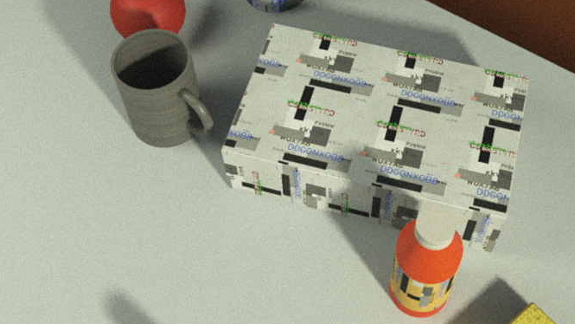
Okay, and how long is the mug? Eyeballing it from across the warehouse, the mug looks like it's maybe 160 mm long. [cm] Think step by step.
Distance ~ 76.3 cm
Opposite edges: (141, 31), (177, 144)
Size in the image = sqrt((177 - 141)**2 + (144 - 31)**2) = 119 px
Focal length ~ 790 px
Real size = distance * size in the image / focal length = 76.3 * 119 / 790 = 11.5 cm
